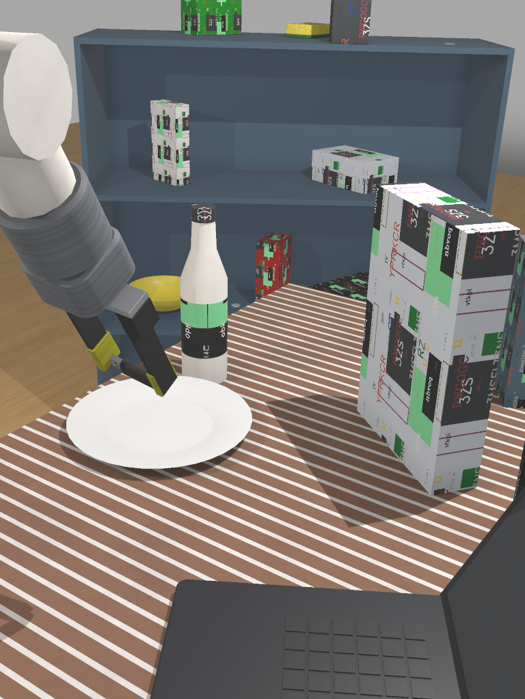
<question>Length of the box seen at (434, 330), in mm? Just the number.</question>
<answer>305</answer>
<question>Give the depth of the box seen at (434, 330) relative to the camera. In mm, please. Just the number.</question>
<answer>780</answer>
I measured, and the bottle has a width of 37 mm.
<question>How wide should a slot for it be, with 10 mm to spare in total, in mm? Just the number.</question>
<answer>47</answer>
